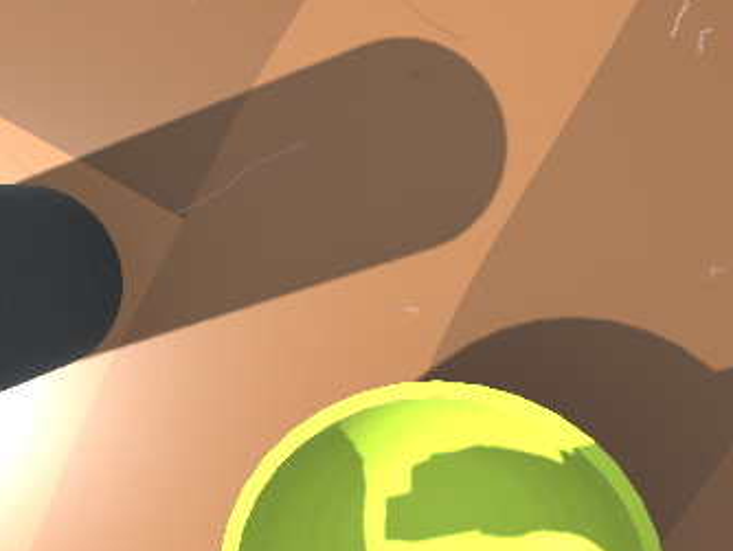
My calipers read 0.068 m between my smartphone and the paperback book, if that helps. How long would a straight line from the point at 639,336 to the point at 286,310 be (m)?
0.074 m.

